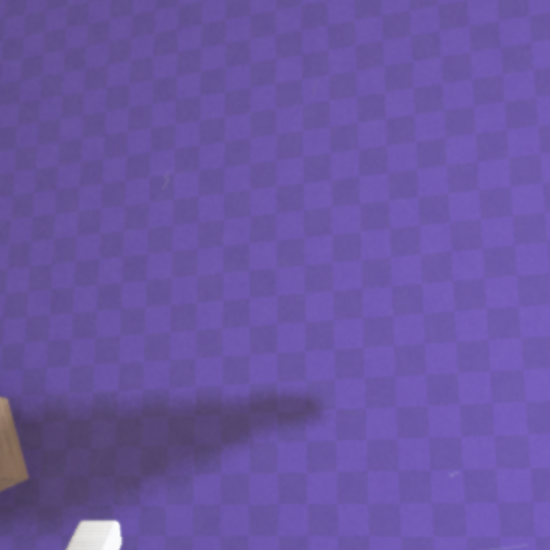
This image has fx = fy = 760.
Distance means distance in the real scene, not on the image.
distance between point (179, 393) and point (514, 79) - 0.174 m
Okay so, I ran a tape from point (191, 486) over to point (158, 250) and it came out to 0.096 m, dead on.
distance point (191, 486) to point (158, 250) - 0.096 m
